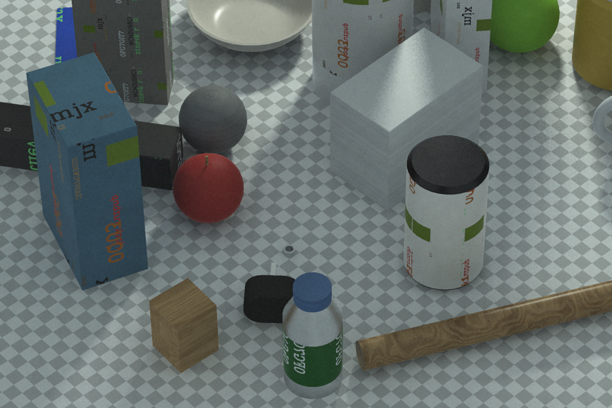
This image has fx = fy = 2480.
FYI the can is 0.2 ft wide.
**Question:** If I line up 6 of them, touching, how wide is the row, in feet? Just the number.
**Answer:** 1.2

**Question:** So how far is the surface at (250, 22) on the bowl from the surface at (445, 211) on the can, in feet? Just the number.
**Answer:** 1.2

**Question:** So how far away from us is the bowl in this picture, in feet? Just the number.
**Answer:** 7

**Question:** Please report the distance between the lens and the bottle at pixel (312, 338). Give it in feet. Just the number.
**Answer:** 5.9

